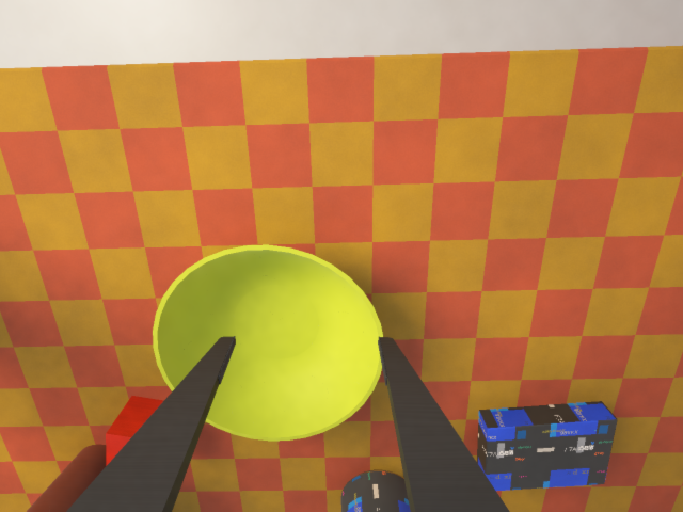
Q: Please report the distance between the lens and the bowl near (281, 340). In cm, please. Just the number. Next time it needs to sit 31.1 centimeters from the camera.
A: 30.2
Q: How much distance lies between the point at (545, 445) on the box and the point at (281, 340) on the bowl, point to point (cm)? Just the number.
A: 22.4
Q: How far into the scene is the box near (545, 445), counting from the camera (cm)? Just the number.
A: 32
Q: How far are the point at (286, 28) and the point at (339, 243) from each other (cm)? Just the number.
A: 71.9
